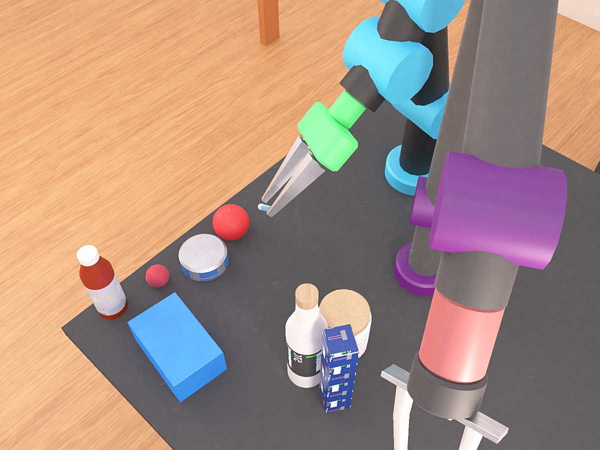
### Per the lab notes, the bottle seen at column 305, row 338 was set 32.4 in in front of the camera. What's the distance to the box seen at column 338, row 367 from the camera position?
31.2 in

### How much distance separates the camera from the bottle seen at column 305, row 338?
32.4 in

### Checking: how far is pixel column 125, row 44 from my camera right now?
101.7 in

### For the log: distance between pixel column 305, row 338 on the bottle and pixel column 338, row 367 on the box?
2.4 in

